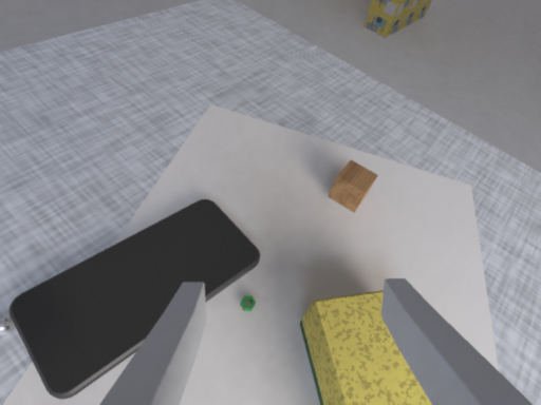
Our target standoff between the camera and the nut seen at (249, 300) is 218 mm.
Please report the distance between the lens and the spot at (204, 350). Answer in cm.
Estimated at 22.8 centimeters.
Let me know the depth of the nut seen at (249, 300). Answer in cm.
That's 25.2 centimeters.
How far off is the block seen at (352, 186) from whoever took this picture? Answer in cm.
The camera is 30.6 centimeters from the block seen at (352, 186).
